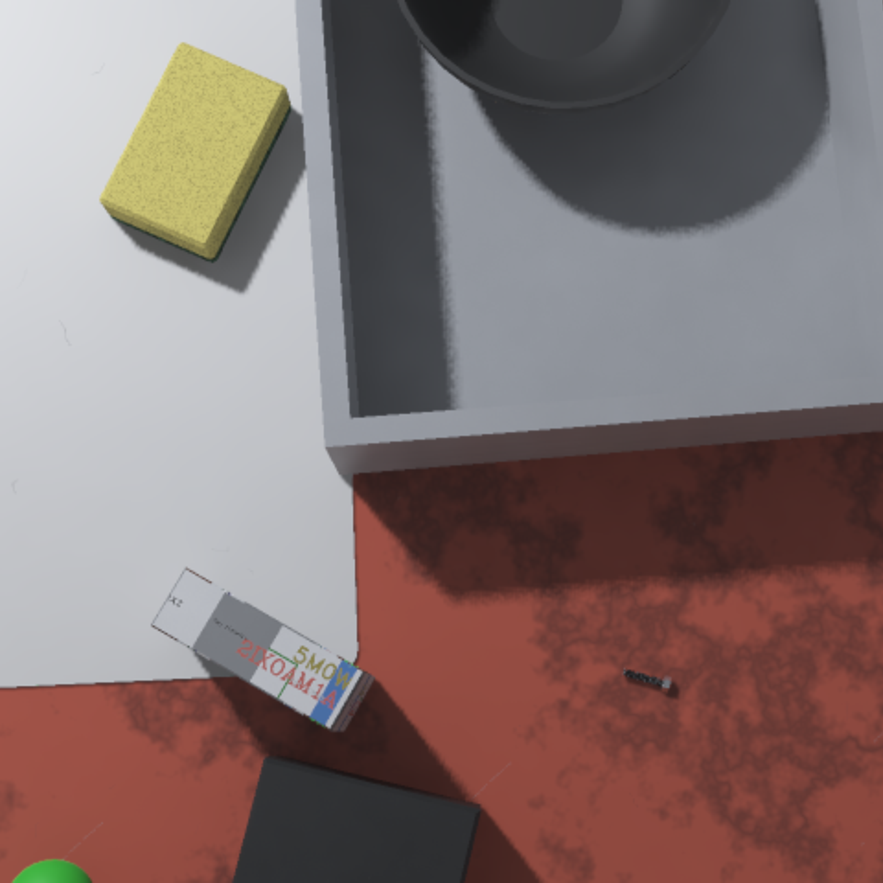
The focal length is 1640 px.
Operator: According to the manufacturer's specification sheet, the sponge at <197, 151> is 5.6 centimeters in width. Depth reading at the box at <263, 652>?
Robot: Approximately 62.6 centimeters
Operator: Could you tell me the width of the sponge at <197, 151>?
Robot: 5.6 centimeters
